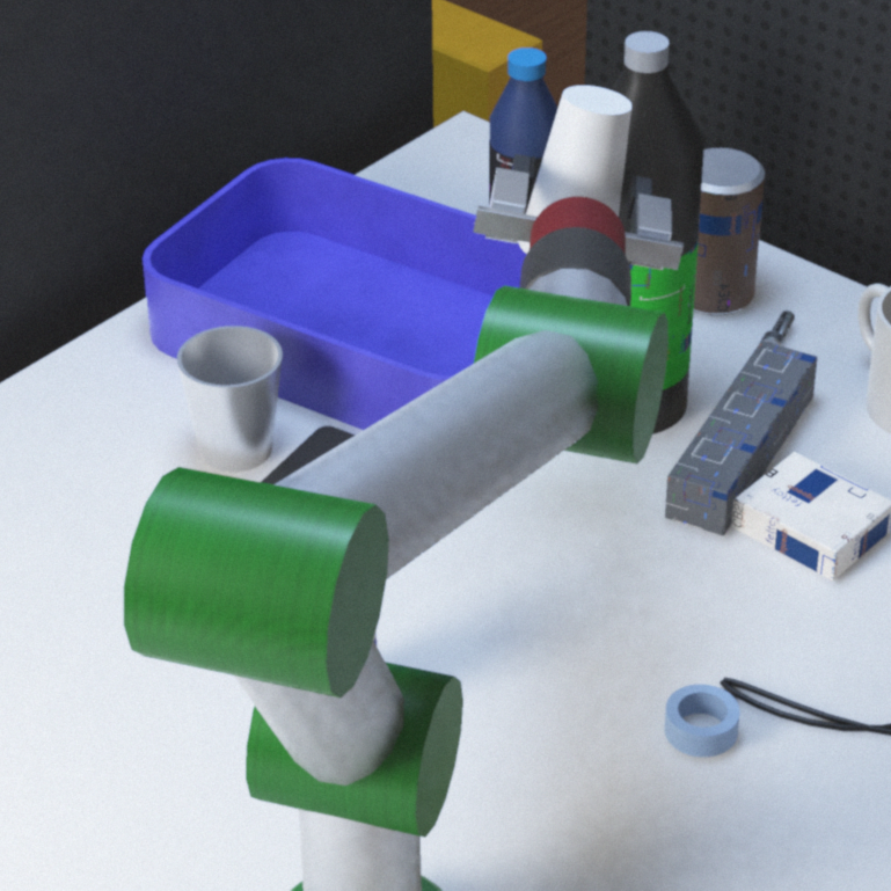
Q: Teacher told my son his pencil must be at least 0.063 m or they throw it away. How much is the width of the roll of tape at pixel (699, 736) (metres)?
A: About 0.05 m
